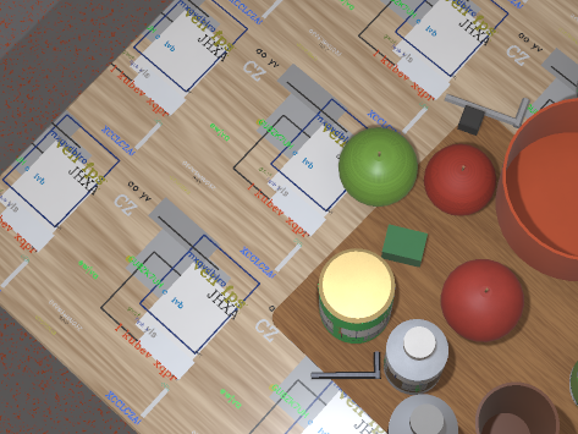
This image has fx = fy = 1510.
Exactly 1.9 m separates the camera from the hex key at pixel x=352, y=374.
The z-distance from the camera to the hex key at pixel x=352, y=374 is 1.9 m.
